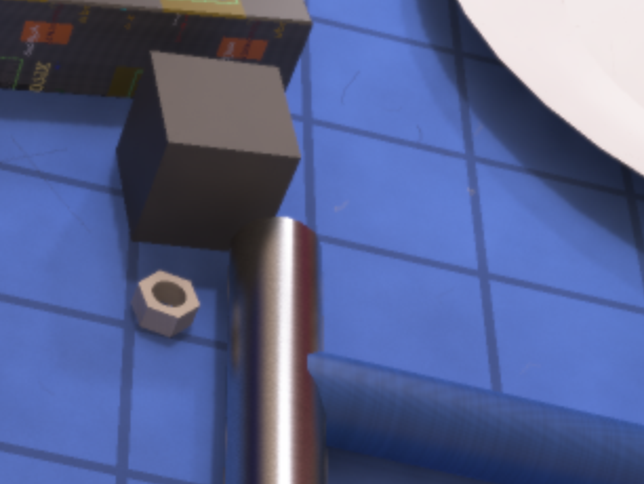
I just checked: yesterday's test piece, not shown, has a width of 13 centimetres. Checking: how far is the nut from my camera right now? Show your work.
Physical span ≈ 1.7 cm
Edge pixels: (136, 293), (193, 314)
Span in pixels = √((193 − 136)² + (314 − 293)²) = 61 px
Focal length ≈ 2210 px
Depth = focal length × physical span / span in pixels = 2210 × 1.7 / 61 = 61.6 cm
